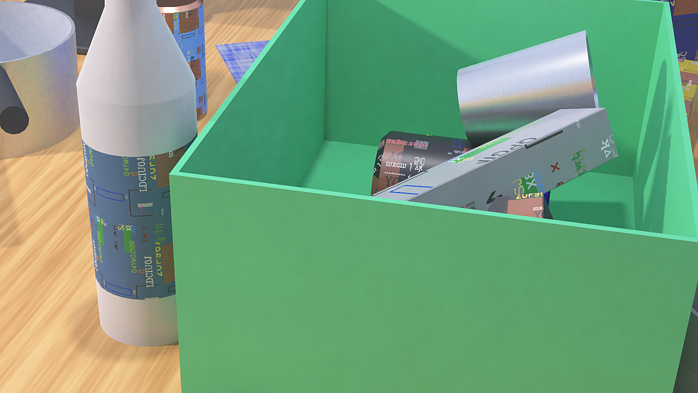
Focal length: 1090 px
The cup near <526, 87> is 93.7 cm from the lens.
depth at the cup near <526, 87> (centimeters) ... 93.7
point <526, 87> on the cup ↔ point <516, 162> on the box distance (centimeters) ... 14.6
